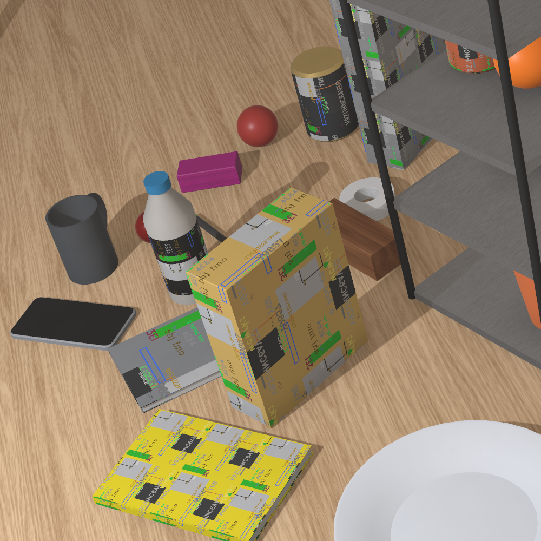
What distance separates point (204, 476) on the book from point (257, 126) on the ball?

0.61 m

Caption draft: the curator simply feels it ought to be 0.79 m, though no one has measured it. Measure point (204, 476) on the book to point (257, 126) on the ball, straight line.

0.61 m

